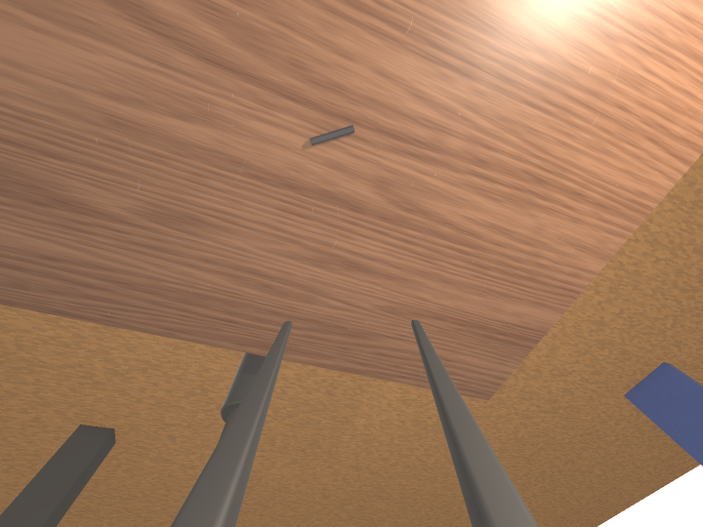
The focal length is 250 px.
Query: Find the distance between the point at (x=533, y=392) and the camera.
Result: 193.5 cm
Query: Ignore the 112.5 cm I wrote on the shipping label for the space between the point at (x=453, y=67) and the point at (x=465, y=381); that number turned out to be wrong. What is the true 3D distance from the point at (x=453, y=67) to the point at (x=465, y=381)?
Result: 55.1 cm
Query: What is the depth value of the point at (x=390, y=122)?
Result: 31.5 cm
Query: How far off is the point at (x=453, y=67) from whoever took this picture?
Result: 29.4 cm
